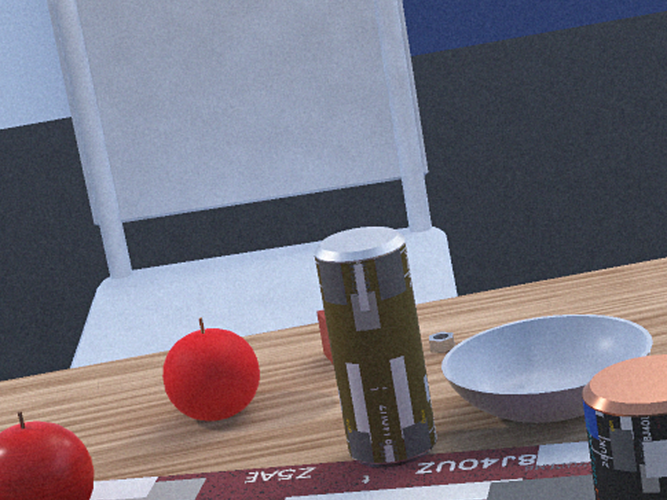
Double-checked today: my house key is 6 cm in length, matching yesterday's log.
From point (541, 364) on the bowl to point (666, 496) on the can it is 37 cm.
